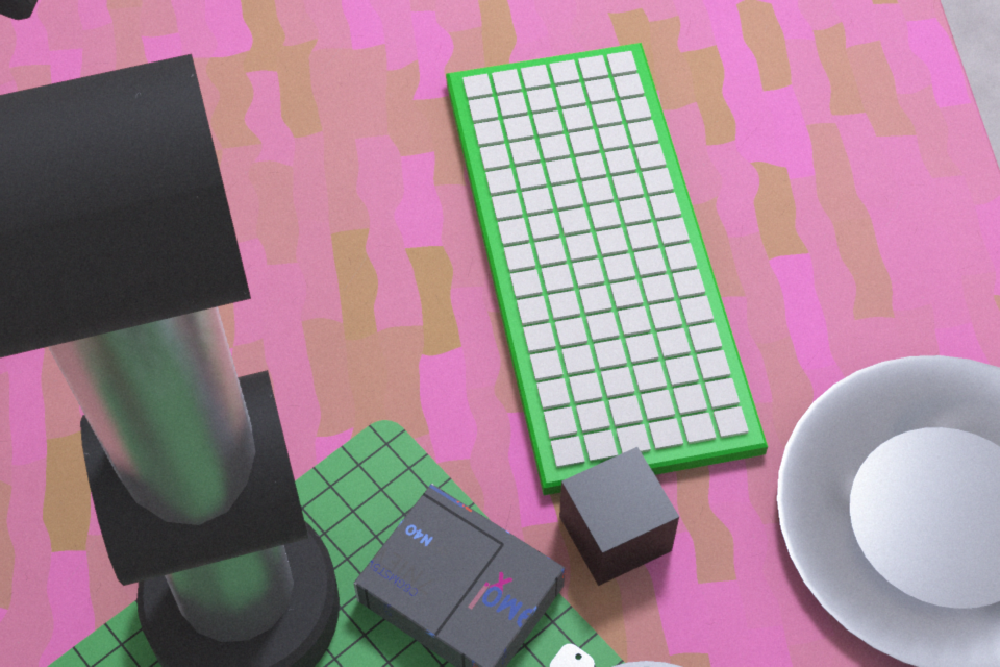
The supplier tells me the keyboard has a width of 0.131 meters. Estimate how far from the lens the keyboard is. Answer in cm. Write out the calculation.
Physical span: about 13.1 cm (as stated)
Edge pixels: (495, 290), (703, 240)
Span in the image = sqrt((703 - 495)^2 + (290 - 240)^2) = 214 px
Focal length: about 1710 px
Distance from the camera = focal length * physical span / span in the image = 1710 * 13.1 / 214 = 104.7 cm
